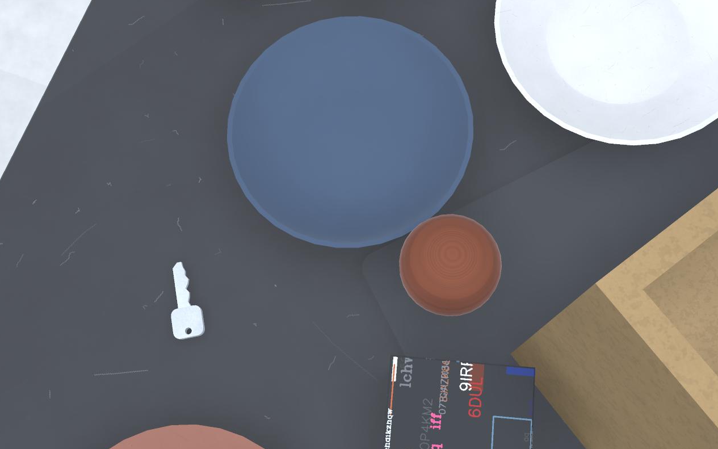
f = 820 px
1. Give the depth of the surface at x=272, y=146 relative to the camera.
It's about 19.8 inches away.
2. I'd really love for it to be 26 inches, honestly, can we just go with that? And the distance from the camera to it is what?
The surface at x=272, y=146 sits about 19.8 inches away.
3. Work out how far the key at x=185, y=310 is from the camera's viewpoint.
I'd estimate 19 inches.
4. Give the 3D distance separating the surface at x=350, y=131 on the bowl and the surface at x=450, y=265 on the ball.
Around 4.9 inches.
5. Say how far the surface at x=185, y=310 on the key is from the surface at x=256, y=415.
They're about 2.9 inches apart.
